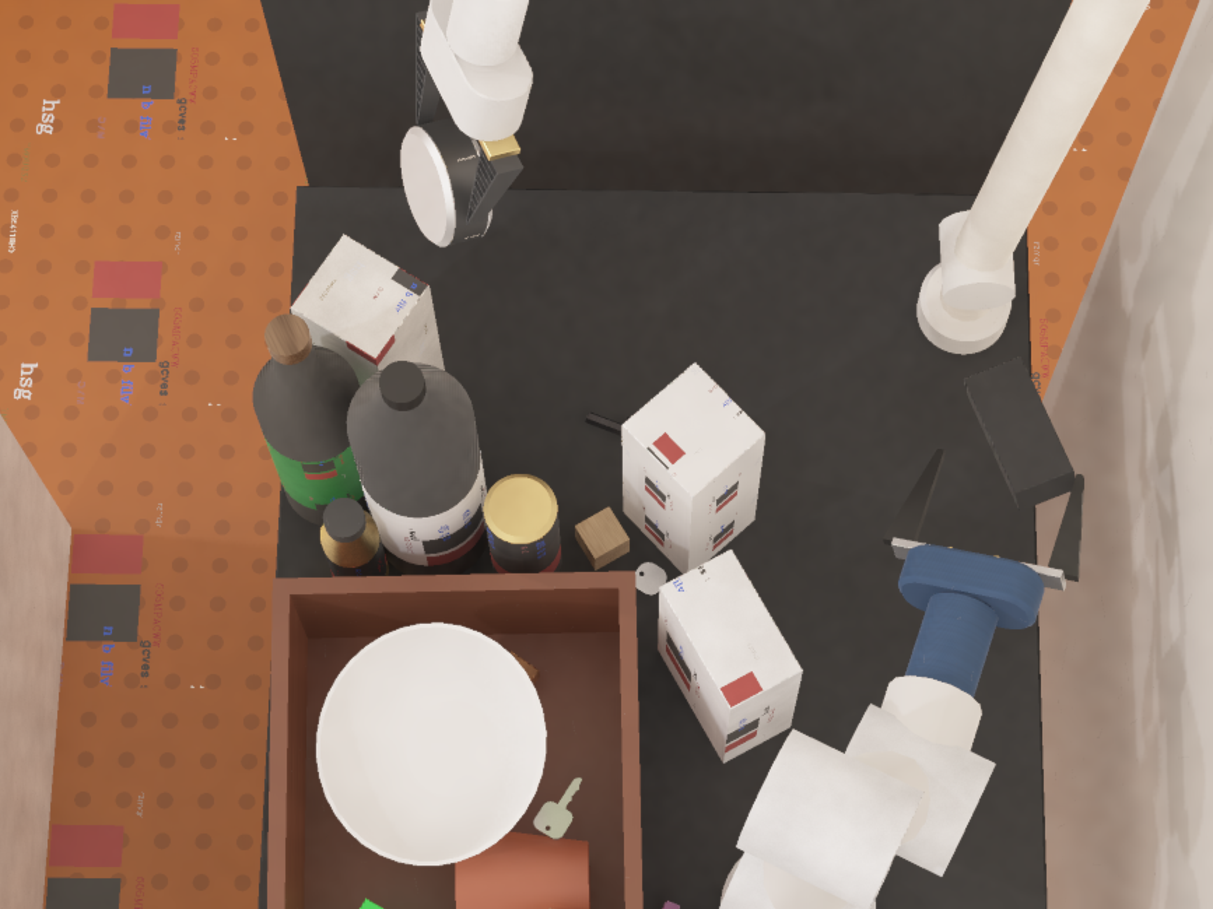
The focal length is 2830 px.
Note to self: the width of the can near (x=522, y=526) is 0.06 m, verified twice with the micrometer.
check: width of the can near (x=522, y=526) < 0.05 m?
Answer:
no
